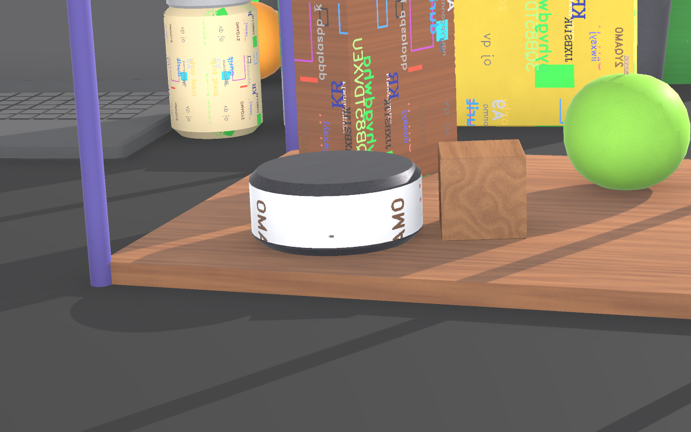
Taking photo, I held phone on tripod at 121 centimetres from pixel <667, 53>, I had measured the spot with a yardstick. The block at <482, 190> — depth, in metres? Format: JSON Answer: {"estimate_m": 0.732}
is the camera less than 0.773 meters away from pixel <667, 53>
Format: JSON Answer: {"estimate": false}
